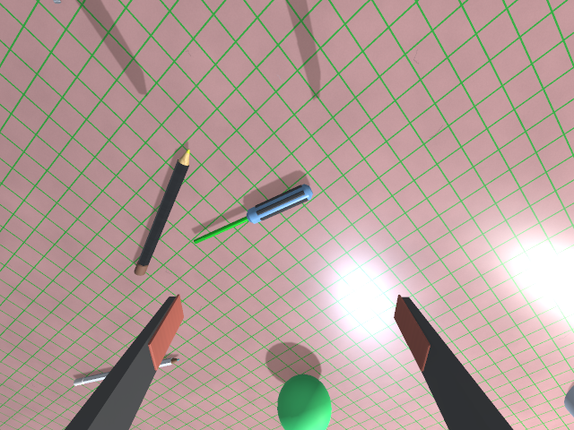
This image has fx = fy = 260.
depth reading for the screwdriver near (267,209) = 20.2 centimetres
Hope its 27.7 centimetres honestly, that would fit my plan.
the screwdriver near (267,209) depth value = 20.2 centimetres
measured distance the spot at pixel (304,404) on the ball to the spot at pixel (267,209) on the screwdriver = 19.7 centimetres
